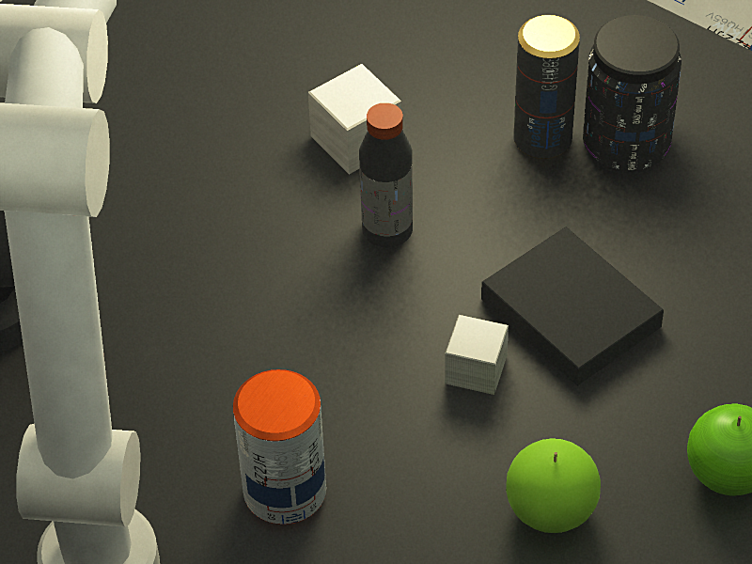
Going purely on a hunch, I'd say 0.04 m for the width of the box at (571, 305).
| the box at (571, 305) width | 0.12 m |
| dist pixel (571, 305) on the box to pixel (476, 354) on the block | 0.11 m |
